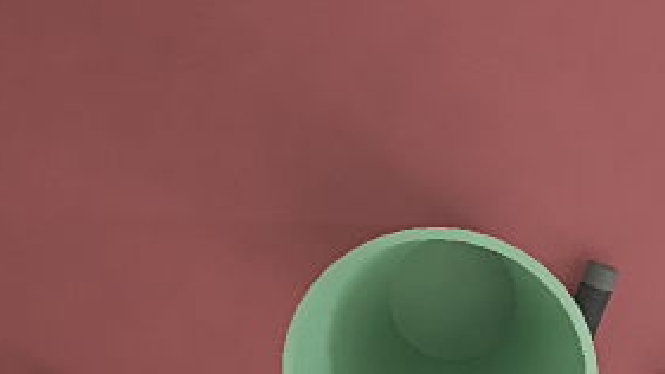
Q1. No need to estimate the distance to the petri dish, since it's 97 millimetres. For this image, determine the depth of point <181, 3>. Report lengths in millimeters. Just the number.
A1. 293

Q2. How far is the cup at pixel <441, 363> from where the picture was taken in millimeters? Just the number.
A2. 266

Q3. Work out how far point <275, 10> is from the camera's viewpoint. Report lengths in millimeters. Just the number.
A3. 283

